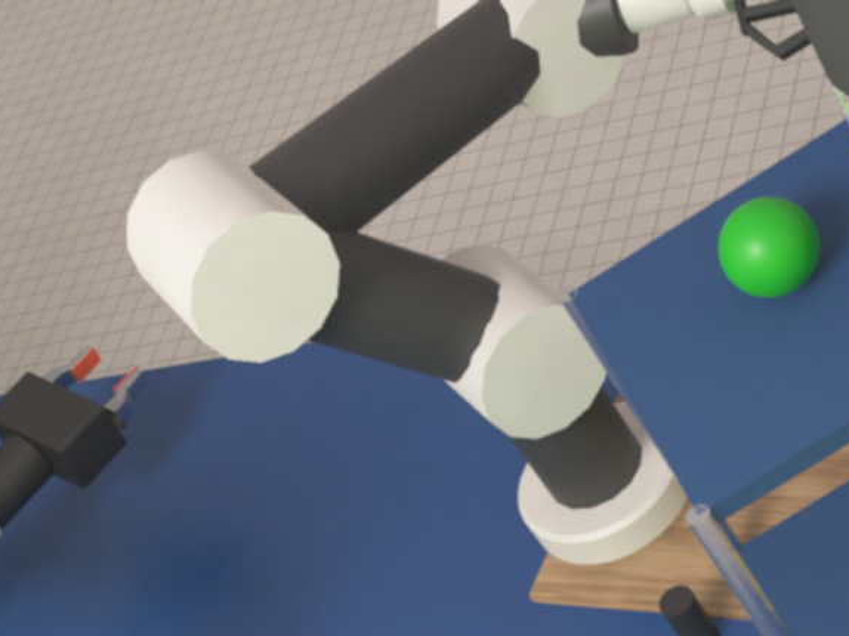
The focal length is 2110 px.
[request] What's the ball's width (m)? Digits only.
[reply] 0.055
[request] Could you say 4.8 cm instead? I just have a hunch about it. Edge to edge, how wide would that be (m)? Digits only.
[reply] 0.055
